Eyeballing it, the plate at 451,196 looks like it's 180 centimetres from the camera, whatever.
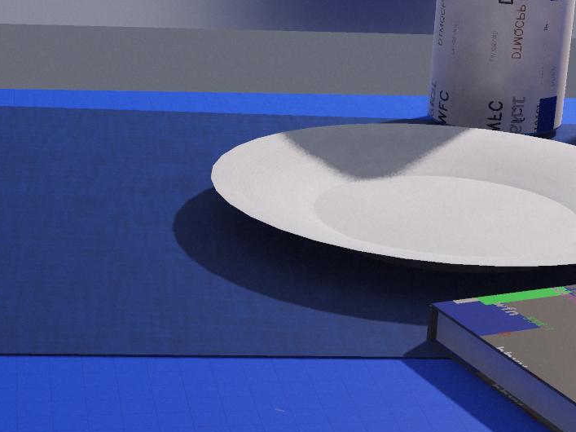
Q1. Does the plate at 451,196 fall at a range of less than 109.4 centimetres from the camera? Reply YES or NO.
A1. YES.

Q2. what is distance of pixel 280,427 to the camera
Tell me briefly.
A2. The distance from the camera to pixel 280,427 is 42.3 centimetres.

